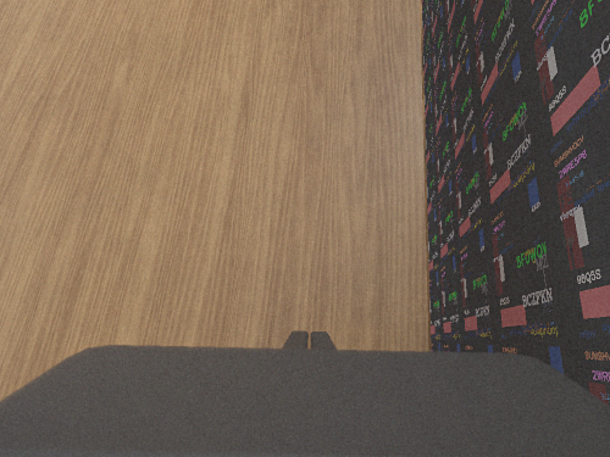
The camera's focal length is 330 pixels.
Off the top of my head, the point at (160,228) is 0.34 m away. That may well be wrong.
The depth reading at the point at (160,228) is 0.287 m.
